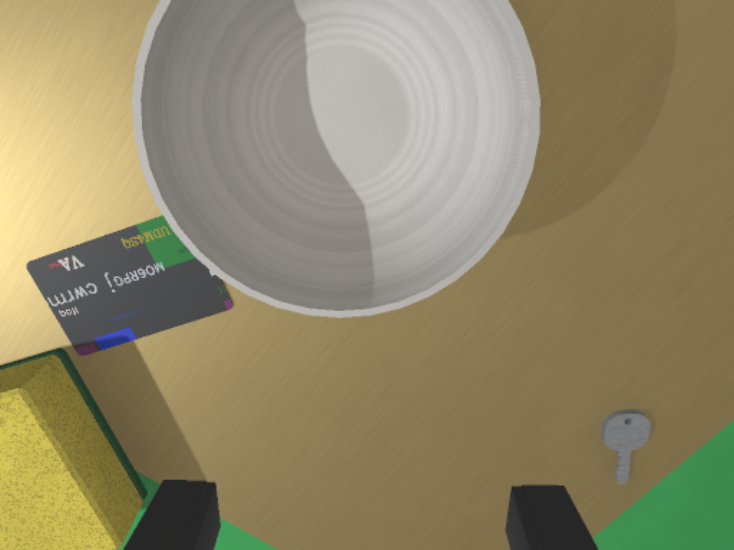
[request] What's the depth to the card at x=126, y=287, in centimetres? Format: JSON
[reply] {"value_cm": 28.6}
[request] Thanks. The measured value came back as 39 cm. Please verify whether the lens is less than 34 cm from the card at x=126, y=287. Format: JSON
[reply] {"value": false}
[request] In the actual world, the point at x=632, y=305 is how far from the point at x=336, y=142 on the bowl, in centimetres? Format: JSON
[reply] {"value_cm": 22.4}
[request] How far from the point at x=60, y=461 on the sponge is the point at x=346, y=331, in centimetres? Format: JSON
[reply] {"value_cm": 20}
